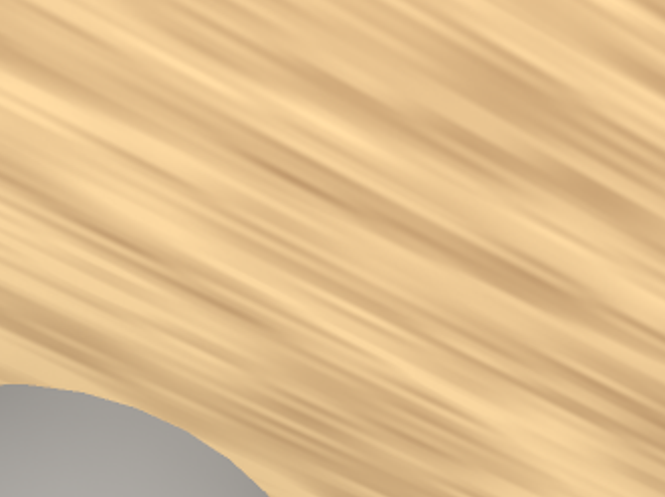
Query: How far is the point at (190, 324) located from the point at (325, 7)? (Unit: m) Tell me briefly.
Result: Estimated: 0.05 m.
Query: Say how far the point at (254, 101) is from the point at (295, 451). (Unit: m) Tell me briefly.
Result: Straight line: 0.06 m.
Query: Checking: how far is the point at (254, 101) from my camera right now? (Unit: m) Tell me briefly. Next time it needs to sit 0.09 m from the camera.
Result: Roughly 0.14 m.
